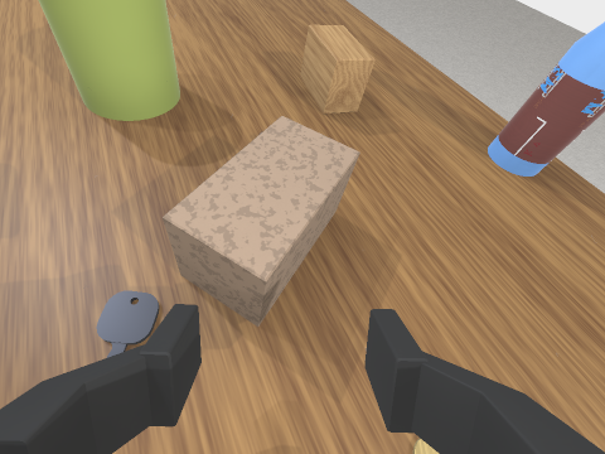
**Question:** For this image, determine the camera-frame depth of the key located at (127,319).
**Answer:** 14.5 centimeters.

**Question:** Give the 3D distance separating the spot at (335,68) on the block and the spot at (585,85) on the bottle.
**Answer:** approx 17.5 centimeters

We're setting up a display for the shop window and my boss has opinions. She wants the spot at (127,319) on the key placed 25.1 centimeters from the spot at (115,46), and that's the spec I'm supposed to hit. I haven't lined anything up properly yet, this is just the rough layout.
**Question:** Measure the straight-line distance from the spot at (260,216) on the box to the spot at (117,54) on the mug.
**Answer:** Roughly 17 centimeters in a straight line.

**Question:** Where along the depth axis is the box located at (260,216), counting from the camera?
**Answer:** The camera is 13.3 centimeters from the box located at (260,216).

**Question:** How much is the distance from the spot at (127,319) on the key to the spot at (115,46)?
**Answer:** Around 17.9 centimeters, point to point.

